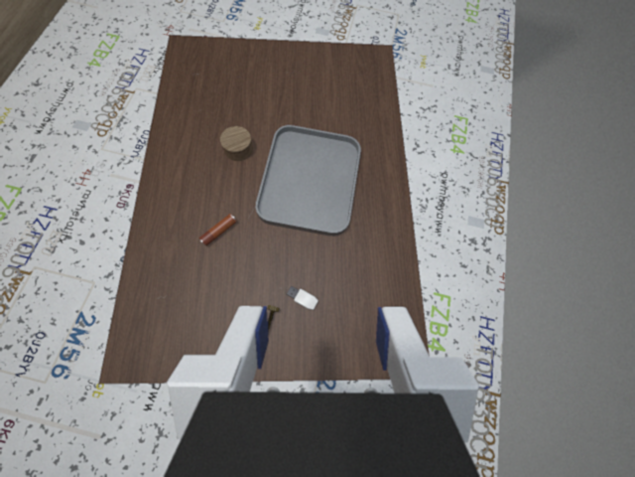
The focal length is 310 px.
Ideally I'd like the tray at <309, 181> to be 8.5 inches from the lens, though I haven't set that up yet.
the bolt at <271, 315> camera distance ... 14.6 inches
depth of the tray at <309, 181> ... 17.3 inches
